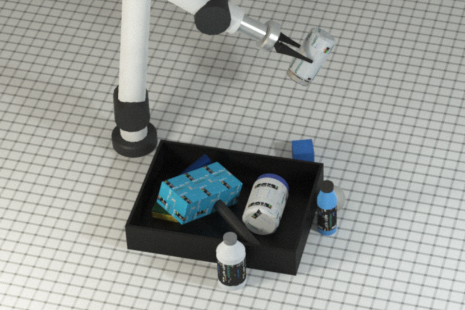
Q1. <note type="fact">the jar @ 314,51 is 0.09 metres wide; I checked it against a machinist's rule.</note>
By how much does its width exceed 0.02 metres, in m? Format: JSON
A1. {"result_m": 0.07}

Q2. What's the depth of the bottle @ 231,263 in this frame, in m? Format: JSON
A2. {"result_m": 5.53}

